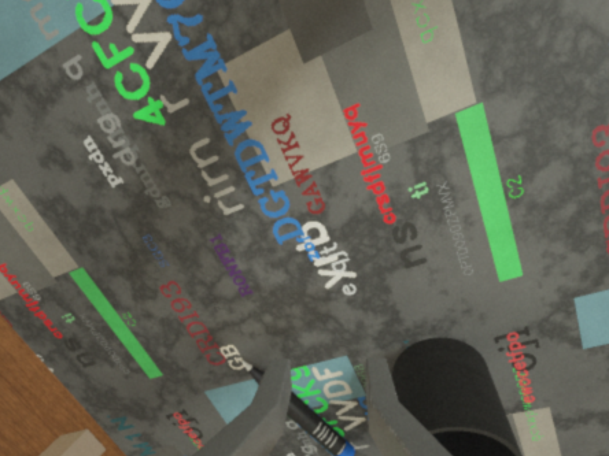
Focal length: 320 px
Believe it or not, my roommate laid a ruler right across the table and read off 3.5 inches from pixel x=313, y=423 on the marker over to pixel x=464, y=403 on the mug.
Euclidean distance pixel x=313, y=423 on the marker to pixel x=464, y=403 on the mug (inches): 3.5
